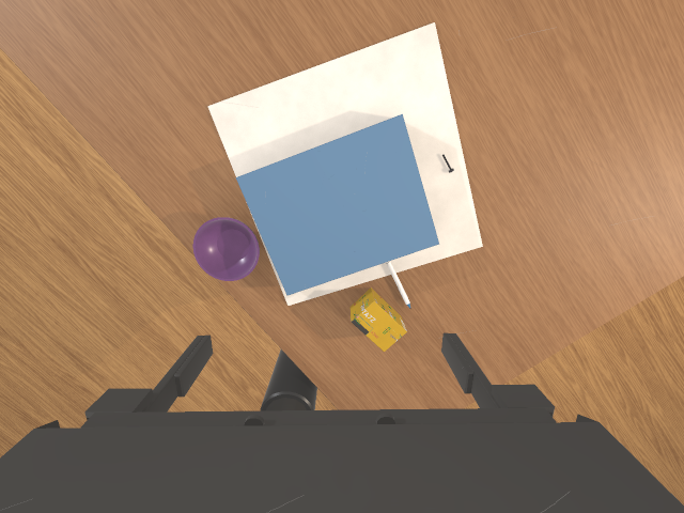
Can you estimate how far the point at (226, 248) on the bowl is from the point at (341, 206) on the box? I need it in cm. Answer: 18.4 centimeters
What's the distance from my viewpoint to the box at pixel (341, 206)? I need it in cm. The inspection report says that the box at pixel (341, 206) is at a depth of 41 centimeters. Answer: 41 centimeters
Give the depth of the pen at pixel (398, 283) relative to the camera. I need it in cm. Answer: 47 centimeters
